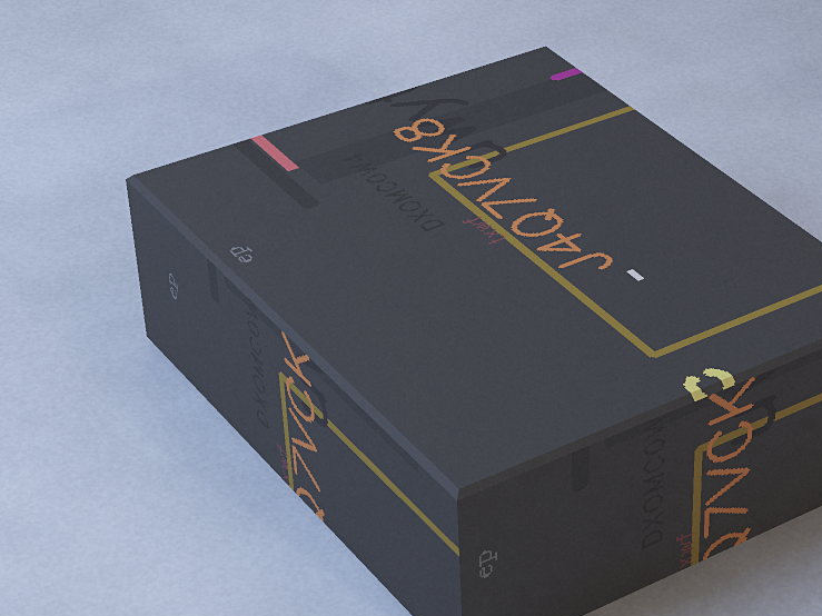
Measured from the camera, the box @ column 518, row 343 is 11.4 in away.
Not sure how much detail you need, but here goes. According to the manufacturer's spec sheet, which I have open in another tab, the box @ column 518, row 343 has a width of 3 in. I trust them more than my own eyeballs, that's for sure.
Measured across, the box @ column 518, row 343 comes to 3 in.
